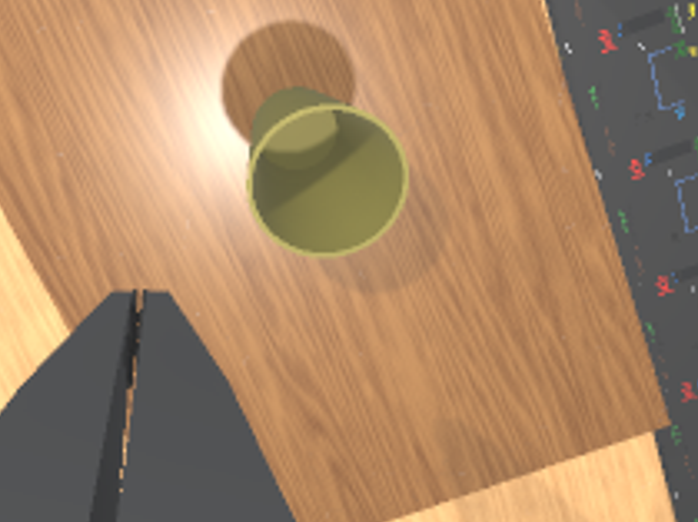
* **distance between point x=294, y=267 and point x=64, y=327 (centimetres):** 17.7
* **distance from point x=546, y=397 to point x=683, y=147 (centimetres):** 118.8
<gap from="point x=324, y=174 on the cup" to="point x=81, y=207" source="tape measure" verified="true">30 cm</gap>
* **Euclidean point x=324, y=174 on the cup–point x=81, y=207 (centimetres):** 30
